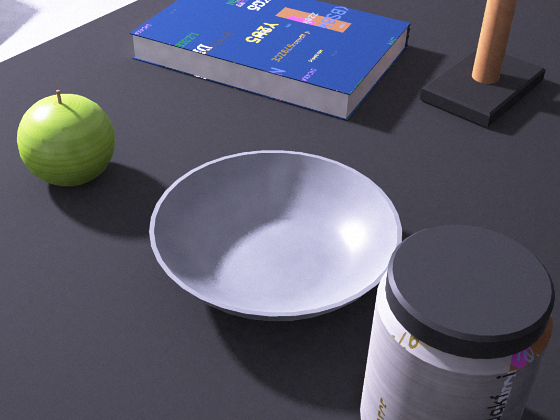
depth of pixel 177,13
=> ~755 mm
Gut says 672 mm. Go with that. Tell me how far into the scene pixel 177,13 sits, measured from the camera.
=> ~755 mm
